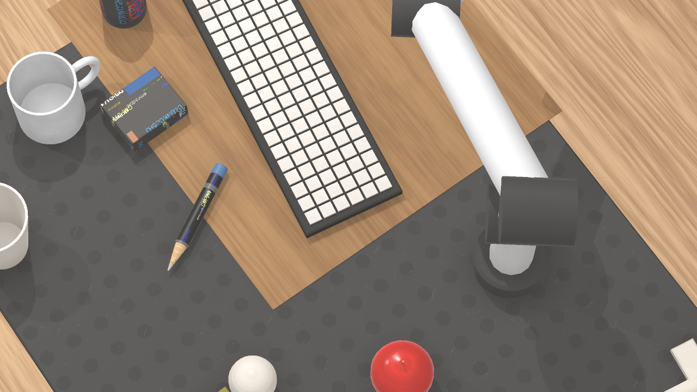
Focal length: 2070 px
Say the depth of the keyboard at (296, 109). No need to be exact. 2.6 meters
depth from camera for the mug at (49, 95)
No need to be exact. 2.6 meters
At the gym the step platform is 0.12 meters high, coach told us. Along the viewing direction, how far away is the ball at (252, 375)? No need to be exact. 2.4 meters
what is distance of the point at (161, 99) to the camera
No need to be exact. 2.6 meters
